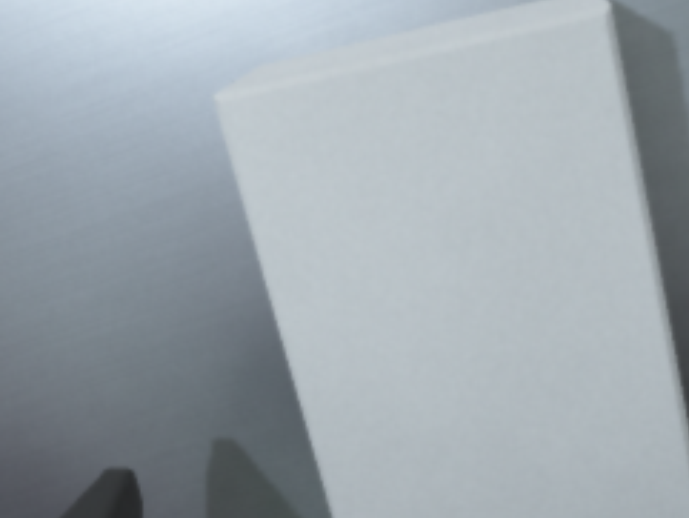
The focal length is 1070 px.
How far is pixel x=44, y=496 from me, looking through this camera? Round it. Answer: roughly 6 inches
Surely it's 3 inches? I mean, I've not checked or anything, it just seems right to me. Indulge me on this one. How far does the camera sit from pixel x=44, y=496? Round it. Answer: roughly 6 inches
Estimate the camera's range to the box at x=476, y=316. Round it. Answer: roughly 5 inches
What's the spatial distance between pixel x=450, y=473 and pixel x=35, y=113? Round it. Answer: roughly 3 inches
